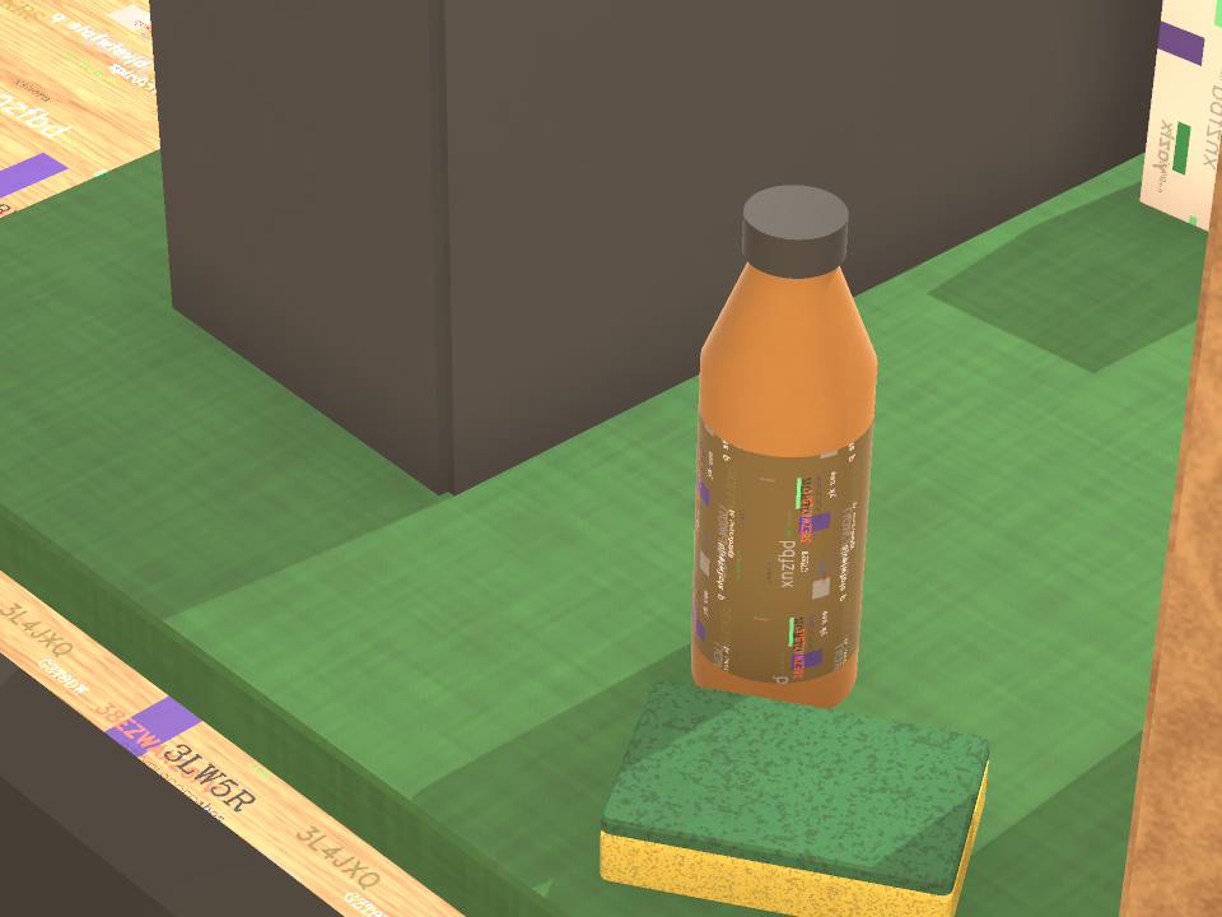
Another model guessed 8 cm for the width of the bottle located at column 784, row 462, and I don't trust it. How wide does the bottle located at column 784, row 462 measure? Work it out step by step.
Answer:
Depth: about 101.1 cm
Opposite edges: (698, 440), (871, 450)
Span in pixels = sqrt((871 - 698)^2 + (450 - 440)^2) = 173 px
Focal length: about 3420 px
Physical span = depth * span in pixels / focal length = 101.1 * 173 / 3420 = 5.1 cm
